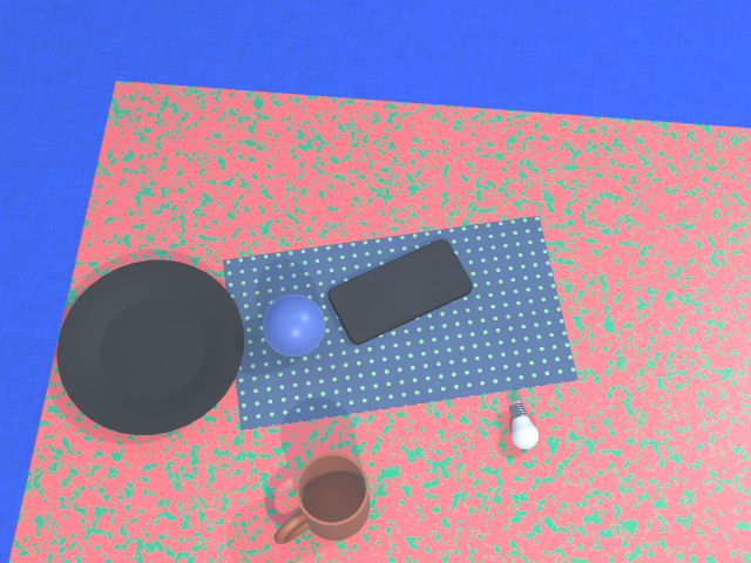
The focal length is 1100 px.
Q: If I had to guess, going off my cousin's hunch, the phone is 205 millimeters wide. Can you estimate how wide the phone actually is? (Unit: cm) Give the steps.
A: Depth ≈ 121.9 cm
Endpoints: (387, 263), (413, 319)
Size in the image = √((413 - 387)² + (319 - 263)²) = 62 px
Real size = depth · size in the image / focal length = 121.9 · 62 / 1100 = 6.9 cm
